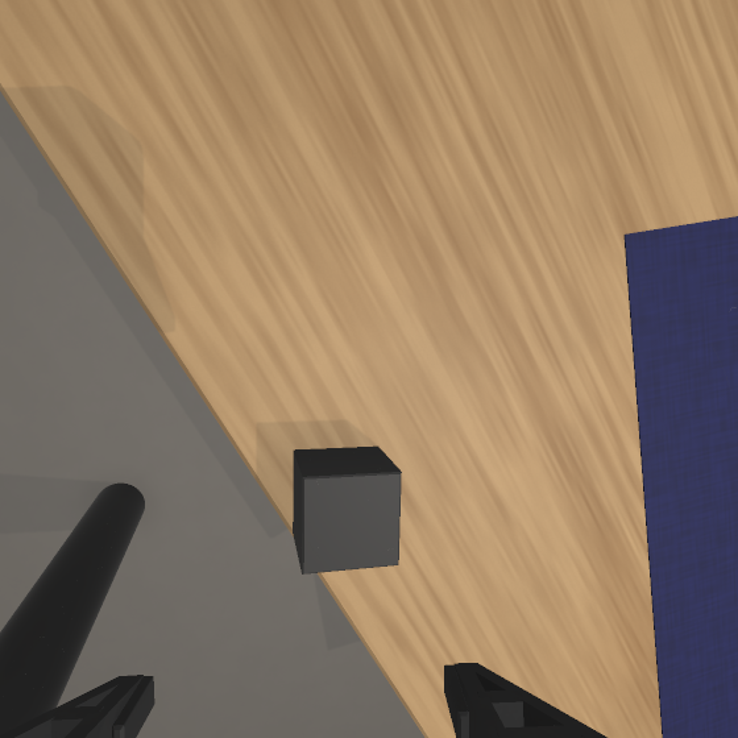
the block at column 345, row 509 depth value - 221 mm.
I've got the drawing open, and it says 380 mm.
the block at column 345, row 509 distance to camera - 380 mm.
